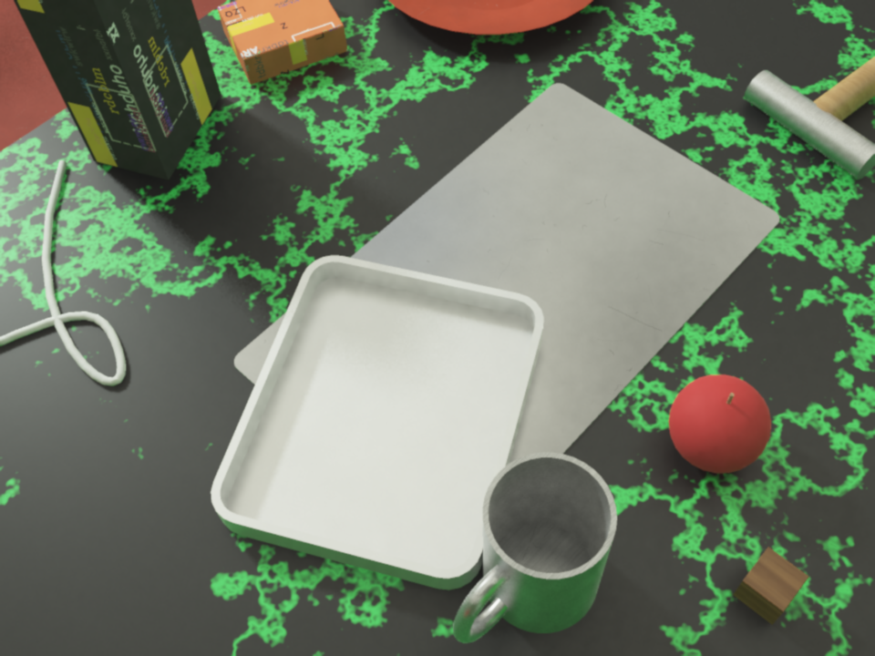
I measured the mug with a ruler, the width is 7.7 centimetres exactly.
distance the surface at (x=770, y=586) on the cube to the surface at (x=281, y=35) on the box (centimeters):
67.6
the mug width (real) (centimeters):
7.7
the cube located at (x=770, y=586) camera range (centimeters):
68.4
